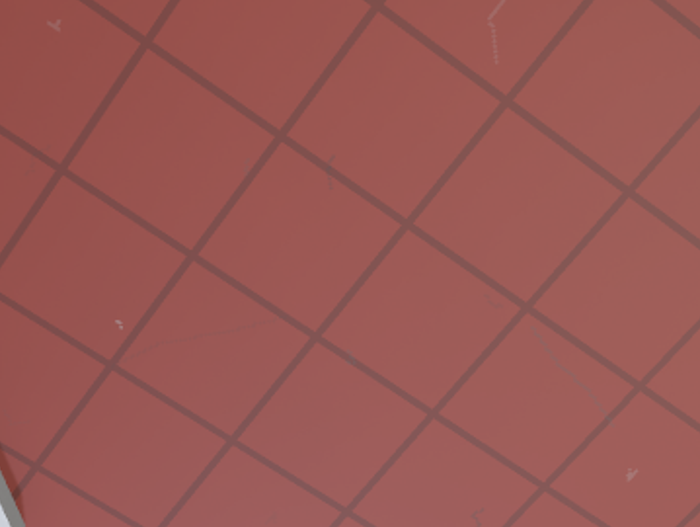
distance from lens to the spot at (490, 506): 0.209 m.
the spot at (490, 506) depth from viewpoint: 0.209 m
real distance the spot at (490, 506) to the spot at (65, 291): 0.08 m
